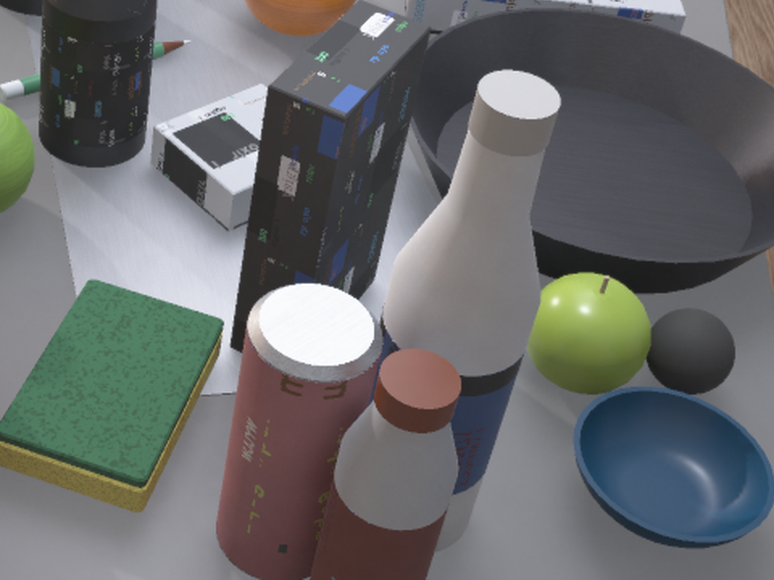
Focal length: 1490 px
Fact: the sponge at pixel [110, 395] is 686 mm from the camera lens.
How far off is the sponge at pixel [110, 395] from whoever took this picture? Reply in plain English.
Depth: 686 mm.
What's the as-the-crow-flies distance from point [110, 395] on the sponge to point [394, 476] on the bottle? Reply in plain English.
176 mm
